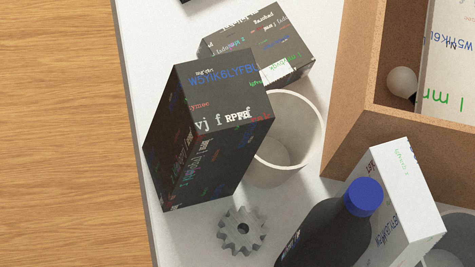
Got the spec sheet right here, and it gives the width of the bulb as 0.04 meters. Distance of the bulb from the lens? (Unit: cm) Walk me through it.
Real span = 4.0 cm (as stated)
Edge pixels: (388, 73), (416, 90)
Span in the image = sqrt((416 - 388)^2 + (90 - 73)^2) = 33 px
Focal length ≈ 1710 px
Depth = focal length * real span / span in the image = 1710 * 4.0 / 33 = 207.3 cm
